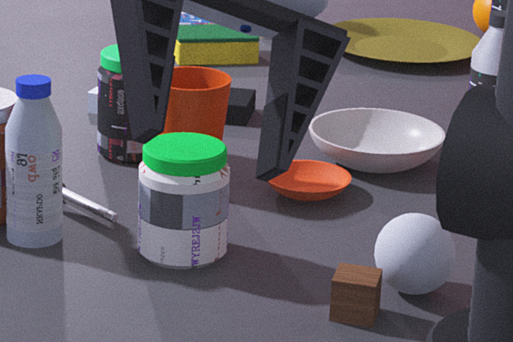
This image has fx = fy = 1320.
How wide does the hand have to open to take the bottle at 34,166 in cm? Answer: 4.7 cm
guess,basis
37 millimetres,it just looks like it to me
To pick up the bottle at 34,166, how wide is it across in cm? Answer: 4.7 cm
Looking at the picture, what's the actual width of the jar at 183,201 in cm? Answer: 7.6 cm
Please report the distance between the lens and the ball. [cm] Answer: 105.9 cm
